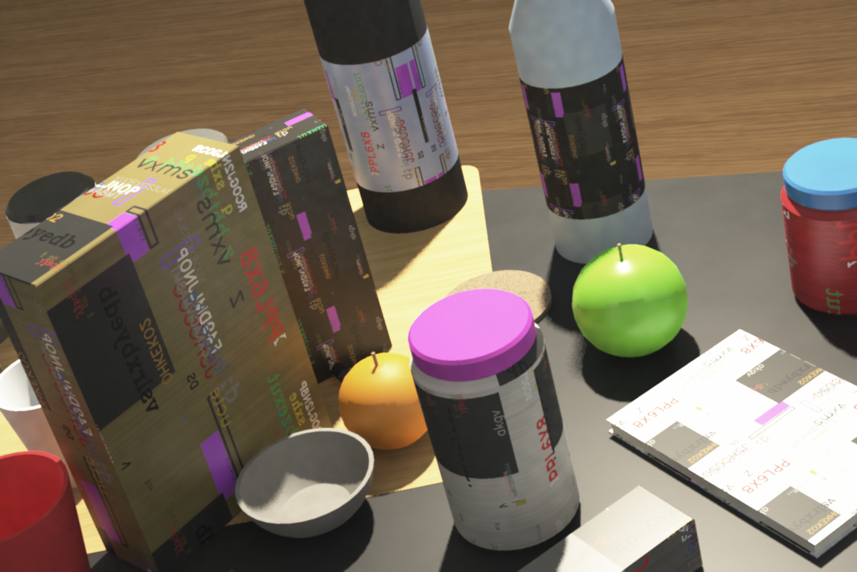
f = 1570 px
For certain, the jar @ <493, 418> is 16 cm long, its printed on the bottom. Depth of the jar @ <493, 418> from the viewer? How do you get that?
True size ≈ 16.0 cm (given)
Edges: (461, 292), (525, 547)
Size in the image = √((525 − 461)² + (547 − 292)²) = 263 px
Depth = focal length × true size / size in the image = 1570 × 16.0 / 263 = 95.5 cm
